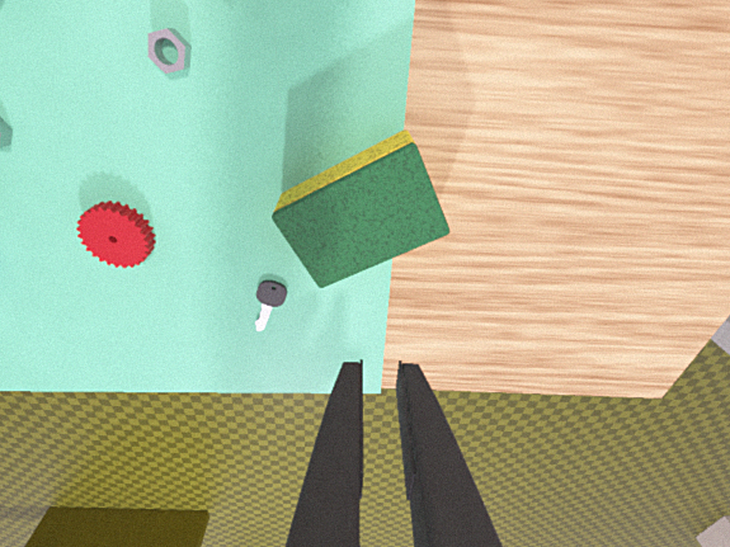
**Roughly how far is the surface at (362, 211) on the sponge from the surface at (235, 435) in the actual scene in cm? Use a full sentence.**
The surface at (362, 211) on the sponge and the surface at (235, 435) are 172.6 centimetres apart.

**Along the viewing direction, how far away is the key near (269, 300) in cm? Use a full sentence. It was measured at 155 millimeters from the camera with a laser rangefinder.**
Relative to the camera, the key near (269, 300) sits at a depth of 15.5 centimetres.

